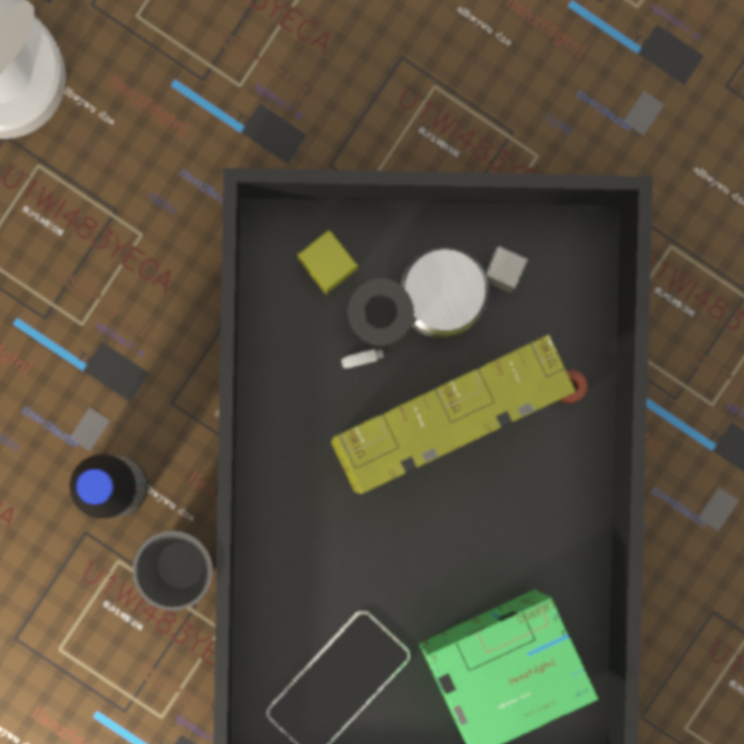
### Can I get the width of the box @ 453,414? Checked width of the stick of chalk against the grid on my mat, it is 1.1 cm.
5.3 cm

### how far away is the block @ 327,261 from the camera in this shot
127 cm

